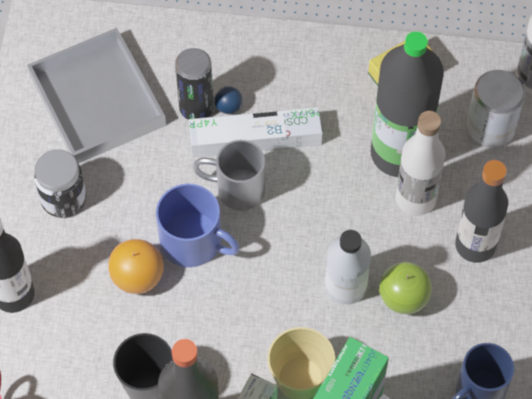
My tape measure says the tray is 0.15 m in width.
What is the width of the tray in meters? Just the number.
0.15
